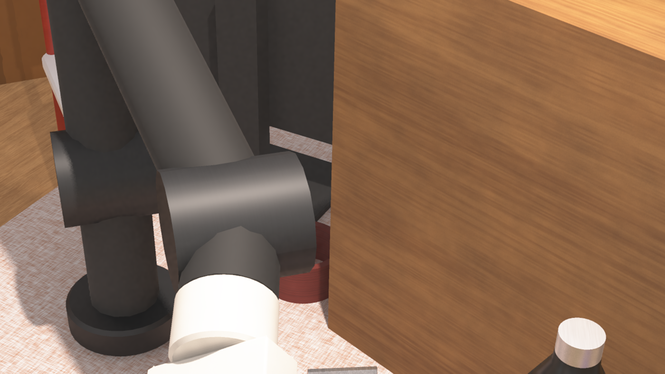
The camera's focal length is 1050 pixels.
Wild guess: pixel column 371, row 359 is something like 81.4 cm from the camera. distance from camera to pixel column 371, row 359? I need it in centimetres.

109.4 cm.

